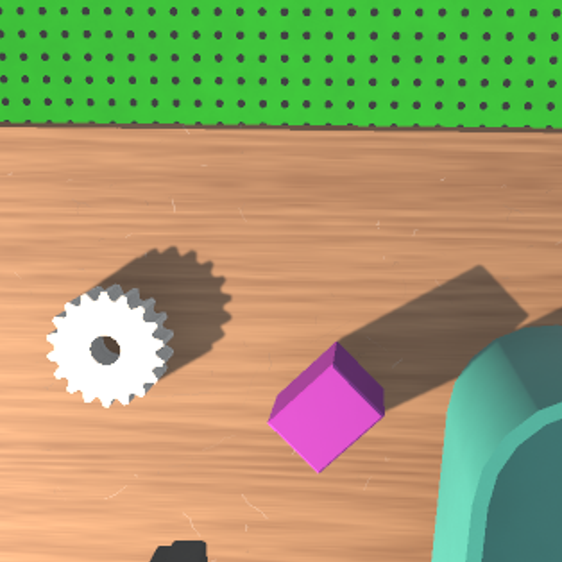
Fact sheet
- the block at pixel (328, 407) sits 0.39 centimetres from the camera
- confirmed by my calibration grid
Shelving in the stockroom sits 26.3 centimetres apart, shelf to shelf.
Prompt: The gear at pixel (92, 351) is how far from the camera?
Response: 31.6 centimetres.

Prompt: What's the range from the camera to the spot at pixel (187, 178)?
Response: 31.2 centimetres.

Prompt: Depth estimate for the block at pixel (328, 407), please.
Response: I think there's been a mix-up: it looks like 28.9 centimetres, not 0.39 centimetres.

